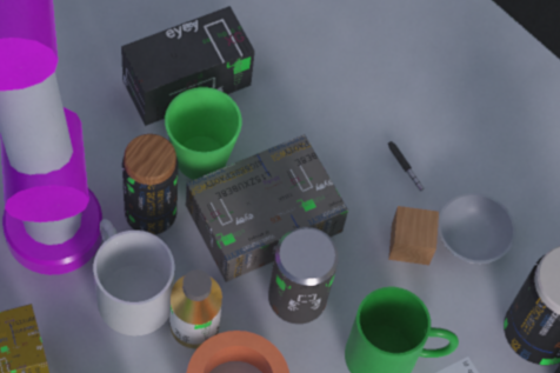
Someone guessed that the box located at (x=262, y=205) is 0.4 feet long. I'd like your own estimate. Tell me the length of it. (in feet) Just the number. 0.5
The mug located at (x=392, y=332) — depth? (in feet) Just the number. 5.2
